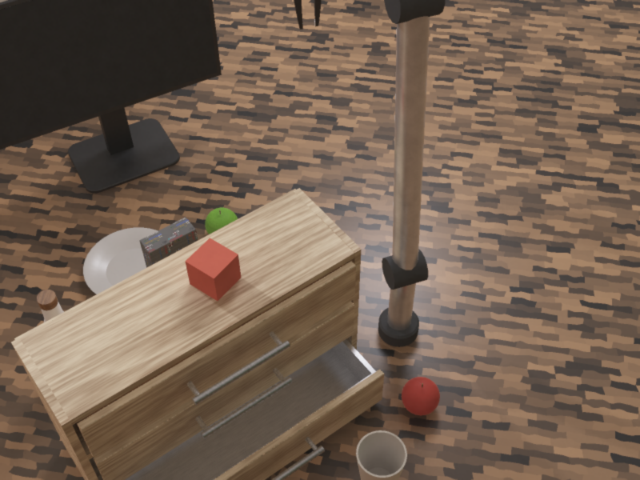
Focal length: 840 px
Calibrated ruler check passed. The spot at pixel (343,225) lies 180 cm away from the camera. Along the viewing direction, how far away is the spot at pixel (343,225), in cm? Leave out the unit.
180
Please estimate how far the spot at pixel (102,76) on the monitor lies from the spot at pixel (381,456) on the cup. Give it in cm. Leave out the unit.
96.6
